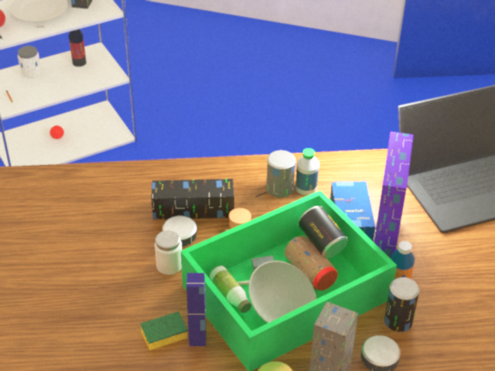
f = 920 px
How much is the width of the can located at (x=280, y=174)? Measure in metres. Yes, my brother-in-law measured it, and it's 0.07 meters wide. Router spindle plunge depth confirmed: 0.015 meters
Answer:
0.07 meters
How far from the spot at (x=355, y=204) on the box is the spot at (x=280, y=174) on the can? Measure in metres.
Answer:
0.21 meters
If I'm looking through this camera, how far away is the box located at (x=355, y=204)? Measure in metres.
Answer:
2.32 meters
